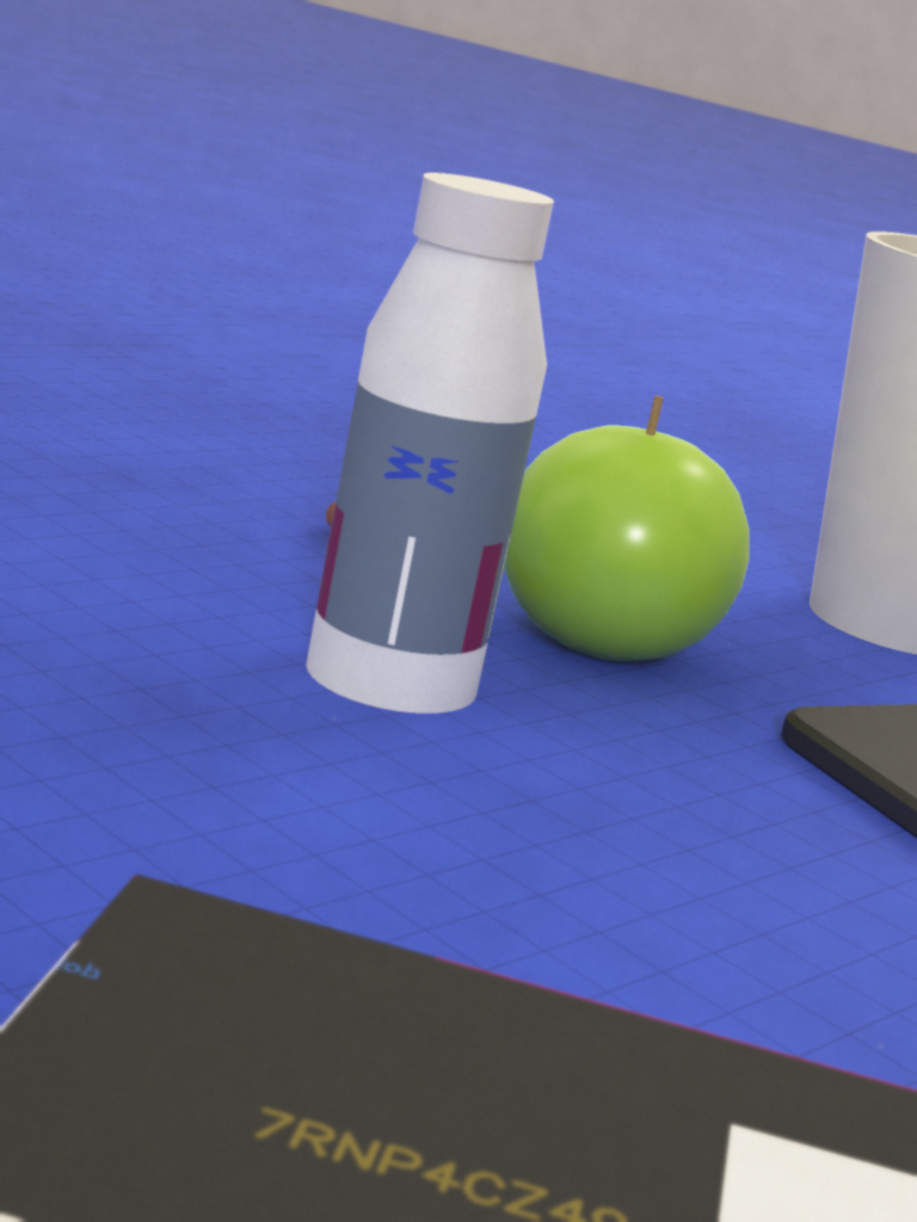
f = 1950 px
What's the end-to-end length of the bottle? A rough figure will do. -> 12 centimetres
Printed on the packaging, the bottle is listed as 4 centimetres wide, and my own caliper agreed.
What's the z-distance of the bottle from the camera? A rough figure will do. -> 42 centimetres
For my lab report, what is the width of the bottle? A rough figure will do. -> 4 centimetres
